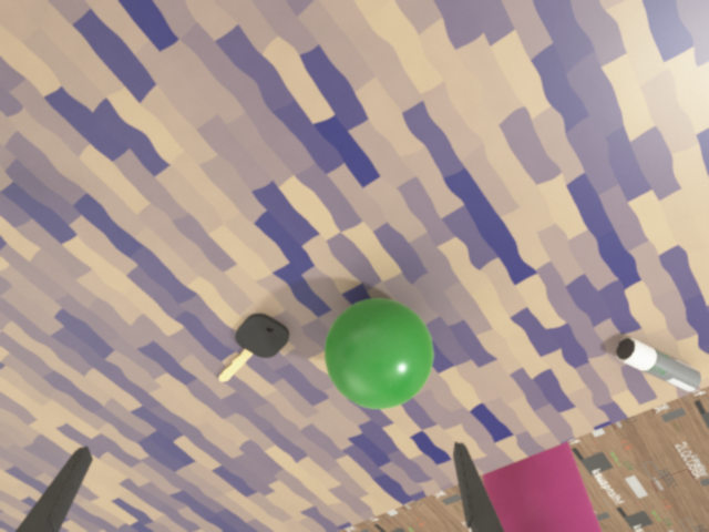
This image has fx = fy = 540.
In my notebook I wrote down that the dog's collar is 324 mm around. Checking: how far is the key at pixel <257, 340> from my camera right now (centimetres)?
about 31.1 cm

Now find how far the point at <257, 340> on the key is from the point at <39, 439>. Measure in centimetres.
about 18.6 cm

